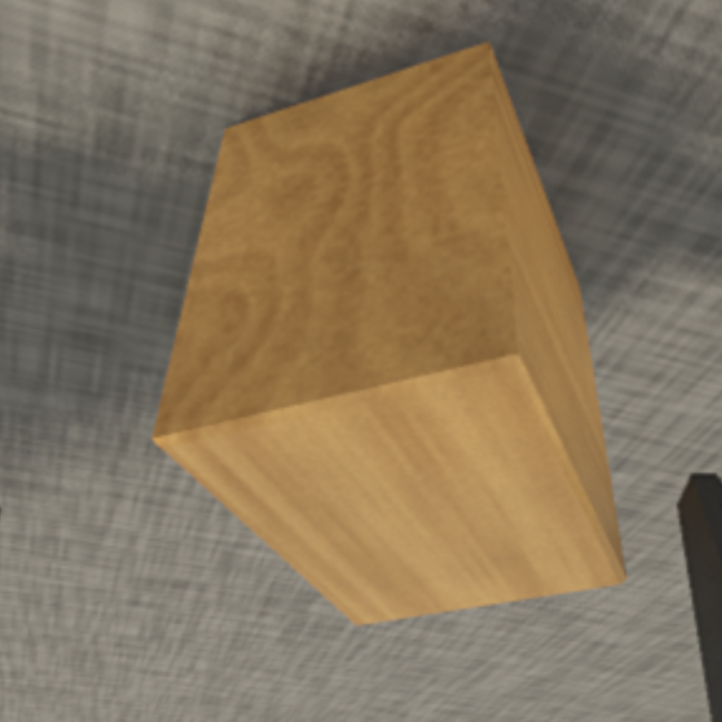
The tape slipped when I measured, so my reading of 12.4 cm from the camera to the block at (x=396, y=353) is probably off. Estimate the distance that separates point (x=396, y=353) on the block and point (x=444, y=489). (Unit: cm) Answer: 2.3
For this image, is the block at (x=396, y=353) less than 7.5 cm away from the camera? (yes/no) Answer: no
